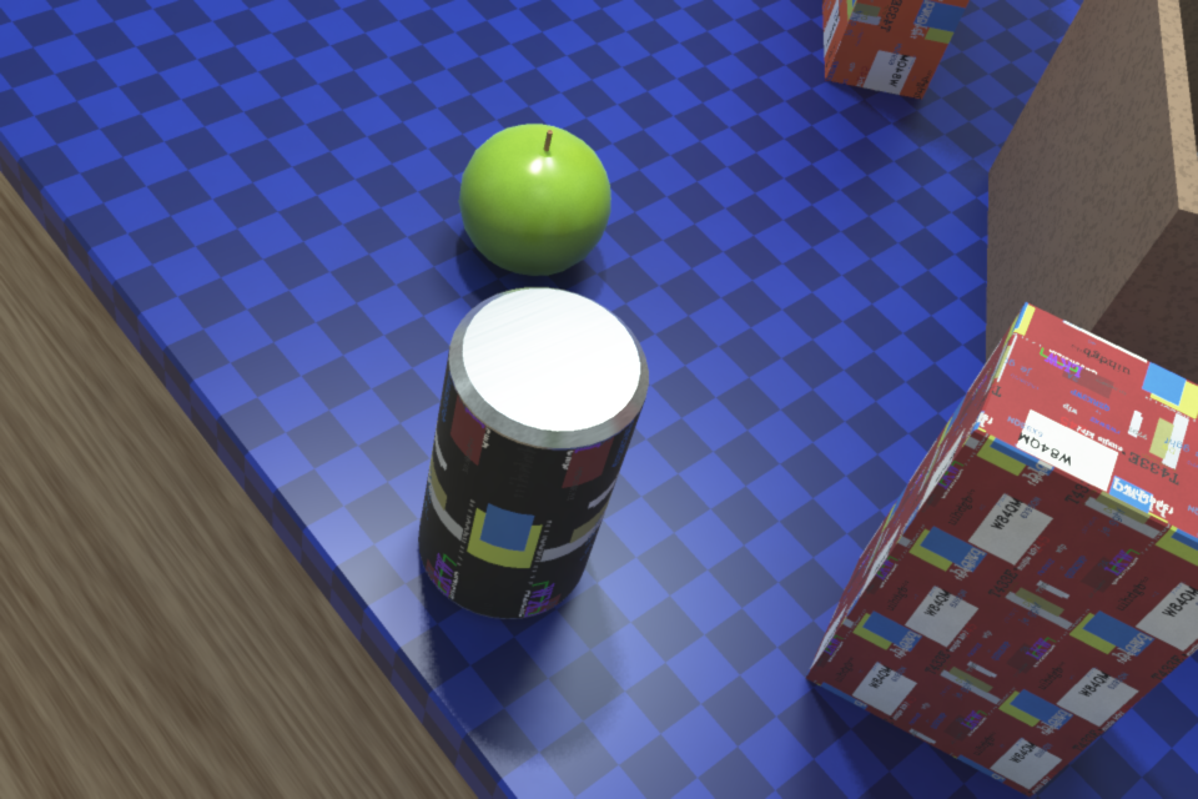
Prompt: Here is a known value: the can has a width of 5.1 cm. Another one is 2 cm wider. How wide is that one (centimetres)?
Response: 7.1 cm

